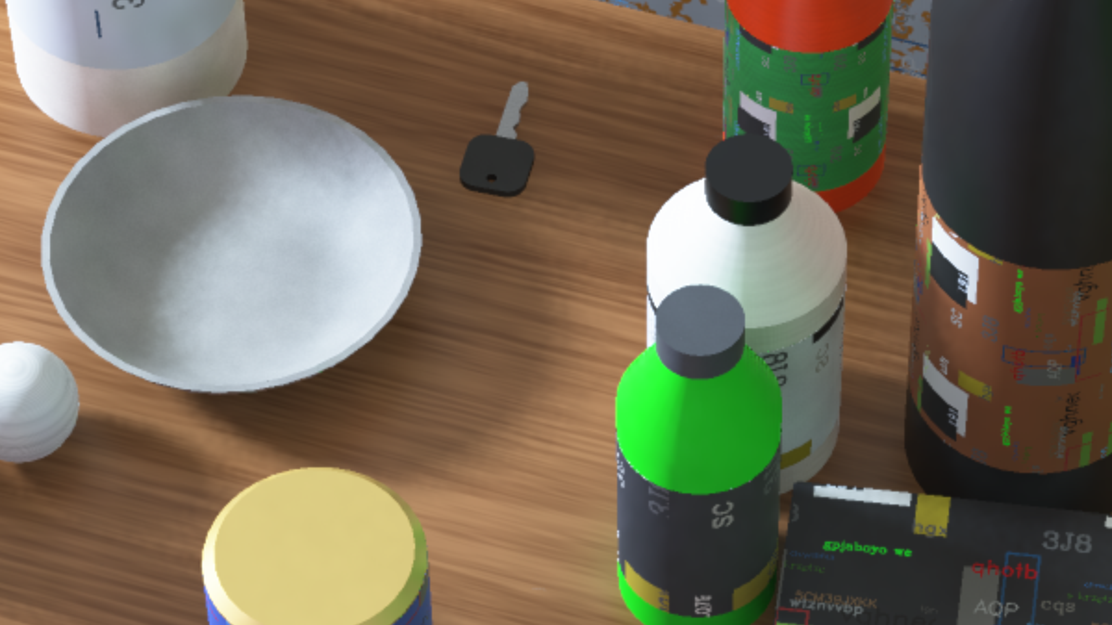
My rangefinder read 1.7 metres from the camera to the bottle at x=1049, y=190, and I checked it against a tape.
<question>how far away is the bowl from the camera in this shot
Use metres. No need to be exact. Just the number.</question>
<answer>1.9</answer>
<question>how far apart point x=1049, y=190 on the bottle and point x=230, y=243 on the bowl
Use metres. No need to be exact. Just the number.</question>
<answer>0.4</answer>
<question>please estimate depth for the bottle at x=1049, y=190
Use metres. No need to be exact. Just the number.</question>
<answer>1.7</answer>
